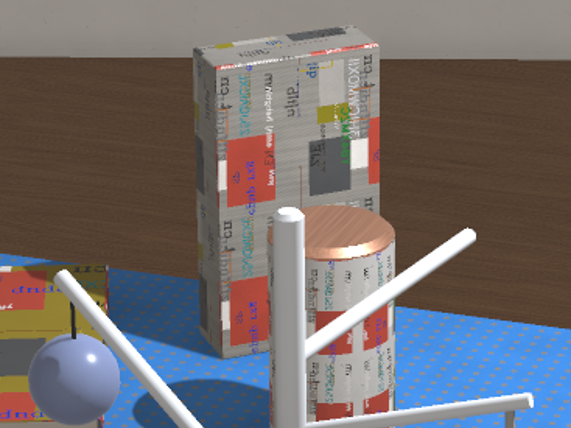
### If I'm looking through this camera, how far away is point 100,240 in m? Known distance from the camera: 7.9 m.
7.9 m

